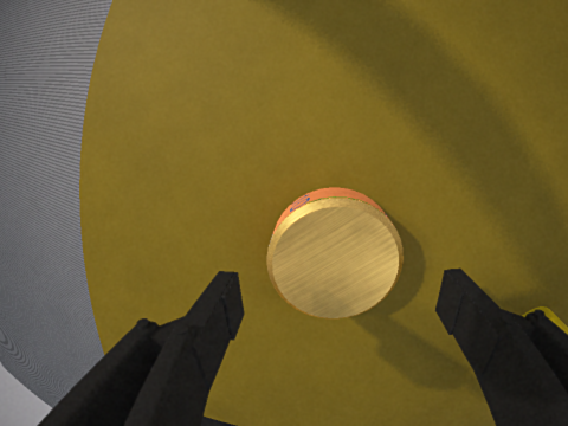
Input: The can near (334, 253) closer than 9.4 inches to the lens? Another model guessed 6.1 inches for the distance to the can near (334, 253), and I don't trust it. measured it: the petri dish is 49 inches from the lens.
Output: yes
